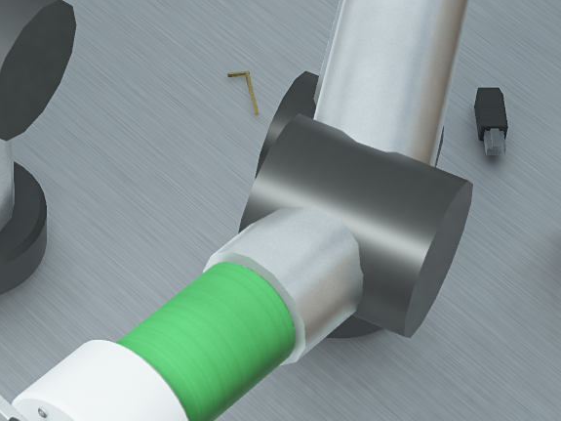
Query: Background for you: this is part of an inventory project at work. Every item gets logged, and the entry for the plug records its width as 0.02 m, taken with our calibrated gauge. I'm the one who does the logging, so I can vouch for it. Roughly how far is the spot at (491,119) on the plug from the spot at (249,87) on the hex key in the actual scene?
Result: 0.16 m.
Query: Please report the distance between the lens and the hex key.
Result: 1.55 m.
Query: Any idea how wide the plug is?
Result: 0.02 m.
